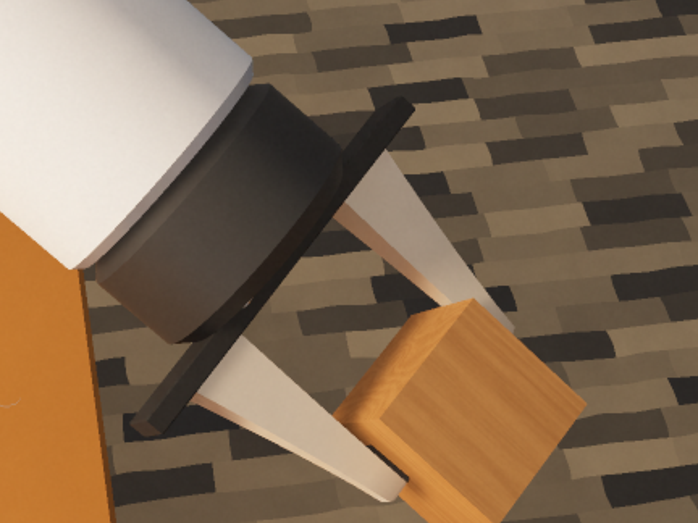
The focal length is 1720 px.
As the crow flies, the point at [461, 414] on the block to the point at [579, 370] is 111.2 centimeters.
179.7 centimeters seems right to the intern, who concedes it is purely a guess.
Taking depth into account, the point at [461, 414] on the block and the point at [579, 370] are 111.2 centimeters apart.
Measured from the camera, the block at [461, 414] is 44.4 centimeters away.
